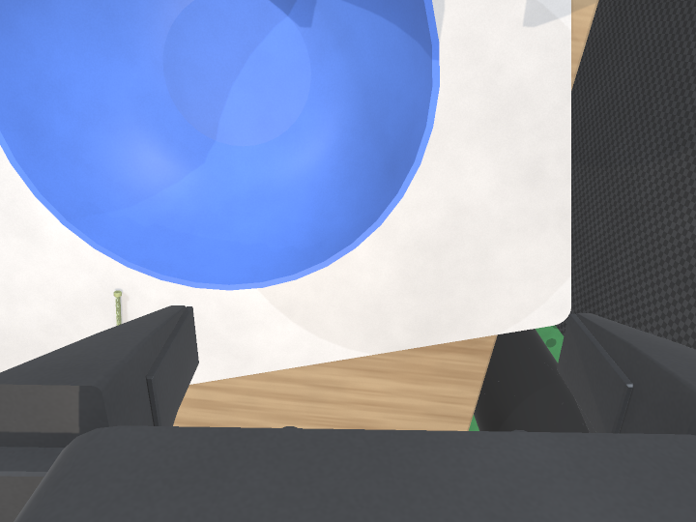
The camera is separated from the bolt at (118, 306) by 326 millimeters.
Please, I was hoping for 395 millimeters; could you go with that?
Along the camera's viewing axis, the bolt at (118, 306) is 326 millimeters out.
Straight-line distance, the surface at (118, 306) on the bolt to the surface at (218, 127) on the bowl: 135 millimeters.
